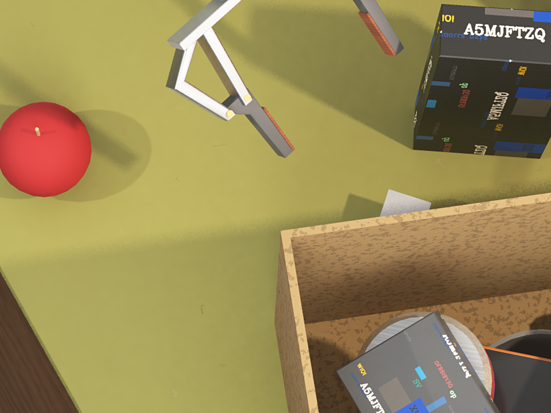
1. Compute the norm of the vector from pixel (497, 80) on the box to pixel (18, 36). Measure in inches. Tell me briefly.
The distance from pixel (497, 80) on the box to pixel (18, 36) is 15 inches.
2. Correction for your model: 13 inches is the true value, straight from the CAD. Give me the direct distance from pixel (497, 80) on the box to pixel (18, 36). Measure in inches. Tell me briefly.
The direct distance between pixel (497, 80) on the box and pixel (18, 36) works out to 13 inches.
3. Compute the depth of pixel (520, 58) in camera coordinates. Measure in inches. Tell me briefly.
Seen from the camera, pixel (520, 58) lies at a depth of 37 inches.
